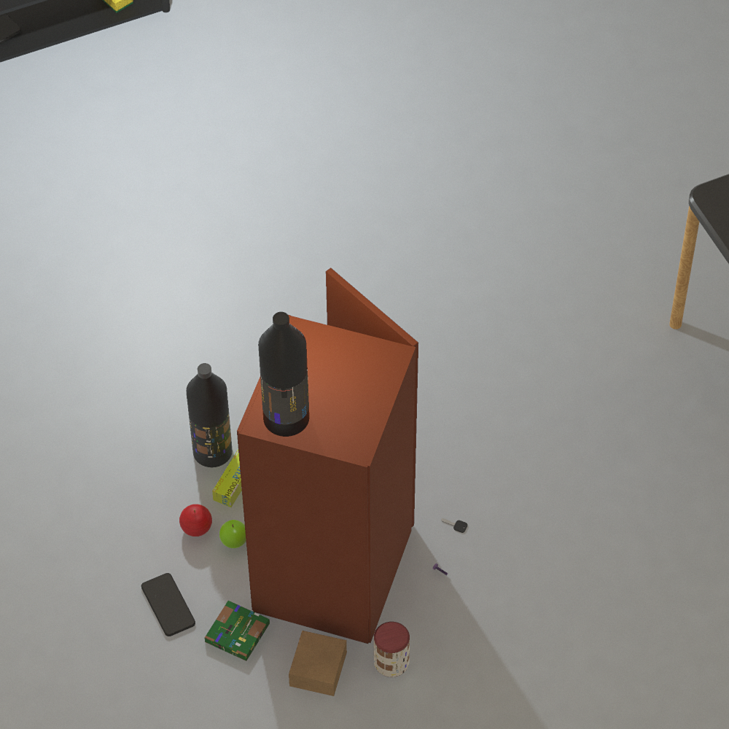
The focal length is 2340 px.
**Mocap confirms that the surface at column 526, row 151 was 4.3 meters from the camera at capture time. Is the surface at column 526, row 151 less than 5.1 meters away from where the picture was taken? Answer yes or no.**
yes

